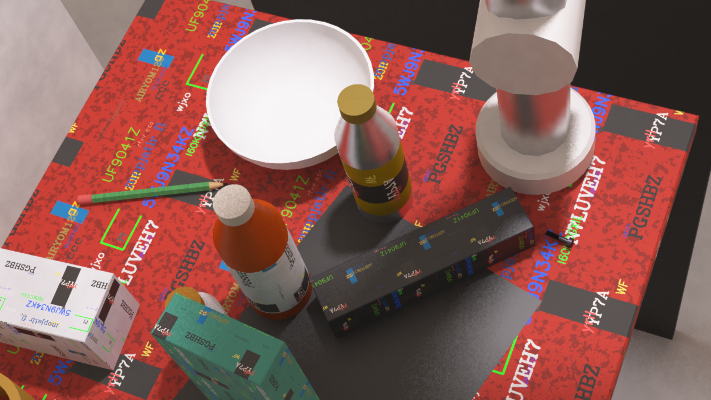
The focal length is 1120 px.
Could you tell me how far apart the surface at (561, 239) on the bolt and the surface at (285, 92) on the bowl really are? Roughly 12.3 in.
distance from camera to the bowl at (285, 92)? Roughly 43.5 in from the viewpoint.
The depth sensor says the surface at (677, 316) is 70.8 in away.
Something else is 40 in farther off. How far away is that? That would be 110.8 in.
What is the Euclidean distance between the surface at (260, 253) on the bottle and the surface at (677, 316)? I get 43.1 in.
